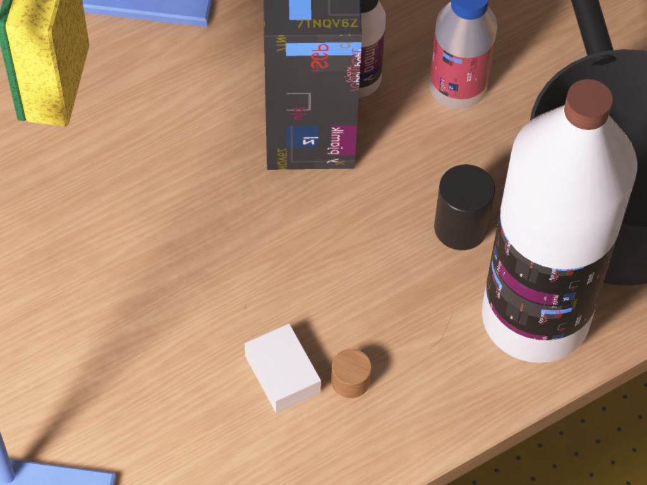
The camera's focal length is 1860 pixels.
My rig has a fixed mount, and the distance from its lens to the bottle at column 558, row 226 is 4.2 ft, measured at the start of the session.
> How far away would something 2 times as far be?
8.4 ft
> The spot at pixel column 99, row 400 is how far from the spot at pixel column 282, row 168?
0.8 ft
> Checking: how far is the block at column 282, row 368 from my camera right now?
4.7 ft
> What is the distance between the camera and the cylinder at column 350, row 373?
4.7 ft
